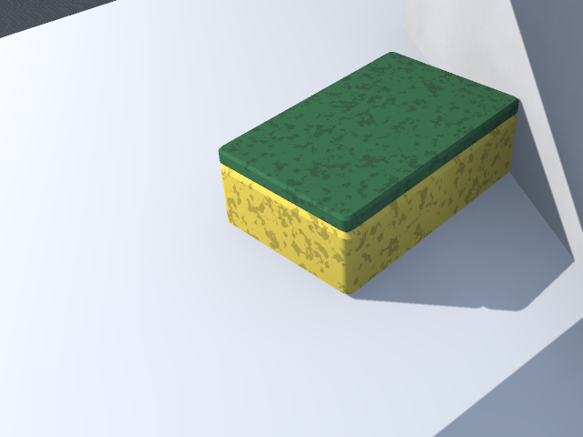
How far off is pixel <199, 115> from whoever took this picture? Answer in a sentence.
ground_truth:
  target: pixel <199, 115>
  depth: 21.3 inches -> That's 21.3 inches.
